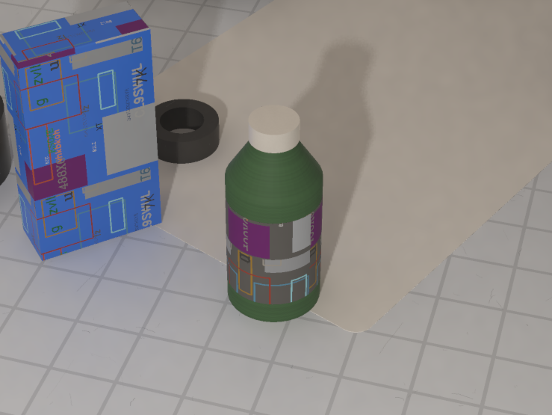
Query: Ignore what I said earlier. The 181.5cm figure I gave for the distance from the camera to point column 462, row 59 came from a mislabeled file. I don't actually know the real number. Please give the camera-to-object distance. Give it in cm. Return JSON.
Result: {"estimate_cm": 113.8}
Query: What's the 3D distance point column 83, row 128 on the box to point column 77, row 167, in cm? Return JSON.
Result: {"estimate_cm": 3}
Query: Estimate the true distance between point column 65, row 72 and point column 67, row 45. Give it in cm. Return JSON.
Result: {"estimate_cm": 1.7}
